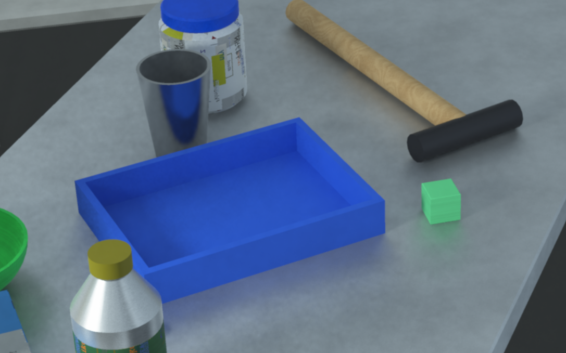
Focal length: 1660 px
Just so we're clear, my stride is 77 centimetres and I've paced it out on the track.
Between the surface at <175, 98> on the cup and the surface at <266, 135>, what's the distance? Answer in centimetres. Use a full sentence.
As the crow flies, the surface at <175, 98> on the cup to the surface at <266, 135> is 9.1 centimetres.

